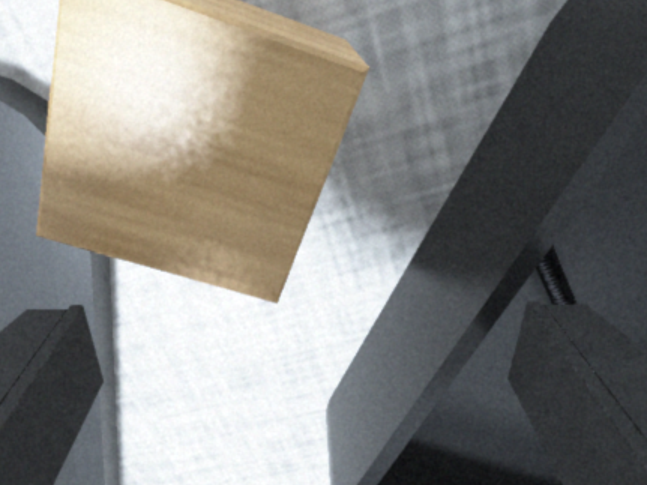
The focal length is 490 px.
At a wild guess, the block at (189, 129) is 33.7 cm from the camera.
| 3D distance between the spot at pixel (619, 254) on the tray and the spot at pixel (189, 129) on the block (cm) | 9.9 |
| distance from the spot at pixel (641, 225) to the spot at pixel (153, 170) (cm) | 10.3 |
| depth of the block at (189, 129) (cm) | 6.2 |
